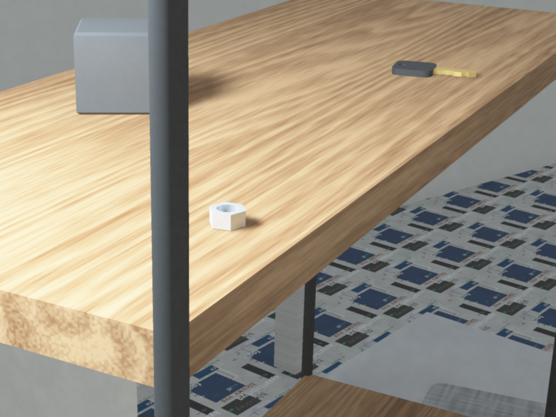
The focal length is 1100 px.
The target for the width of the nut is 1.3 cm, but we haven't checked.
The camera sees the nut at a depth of 31.3 cm.
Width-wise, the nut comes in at 1 cm.
